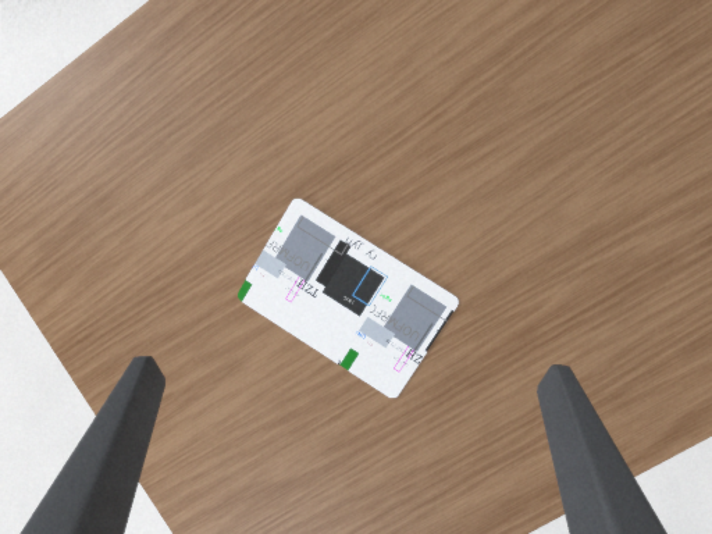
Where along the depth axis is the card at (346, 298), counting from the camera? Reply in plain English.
The depth is 8.4 inches.
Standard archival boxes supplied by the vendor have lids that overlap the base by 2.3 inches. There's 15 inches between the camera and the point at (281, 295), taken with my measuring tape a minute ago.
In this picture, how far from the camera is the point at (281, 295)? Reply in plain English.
It's 15 inches away.
